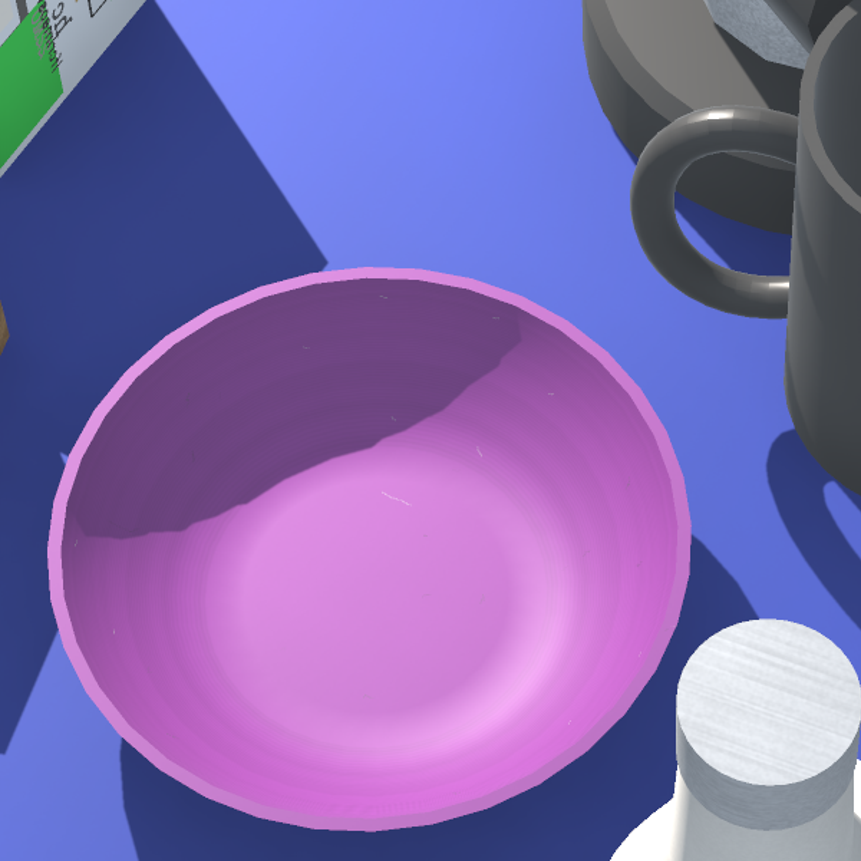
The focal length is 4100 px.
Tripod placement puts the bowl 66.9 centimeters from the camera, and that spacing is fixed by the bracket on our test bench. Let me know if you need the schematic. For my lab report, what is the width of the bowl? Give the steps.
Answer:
Distance from the camera = 66.9 cm, as given
Endpoints: (48, 548), (689, 548)
Size in pixels = 689 − 48 = 641 px
True size = distance from the camera × size in pixels / focal length = 66.9 × 641 / 4100 = 10.5 cm
